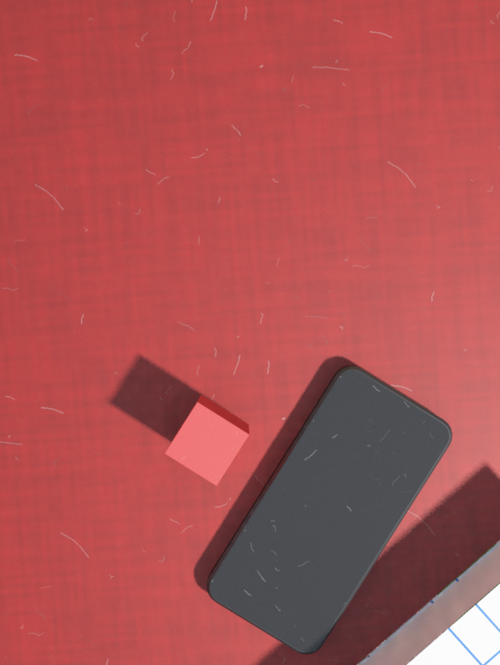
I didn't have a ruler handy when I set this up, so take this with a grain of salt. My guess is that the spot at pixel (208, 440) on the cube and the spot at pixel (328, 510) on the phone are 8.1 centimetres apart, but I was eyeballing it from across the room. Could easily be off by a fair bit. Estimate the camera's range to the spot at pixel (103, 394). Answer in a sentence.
That's 35.6 centimetres.

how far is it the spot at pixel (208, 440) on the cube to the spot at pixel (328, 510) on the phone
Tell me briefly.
~7.5 centimetres

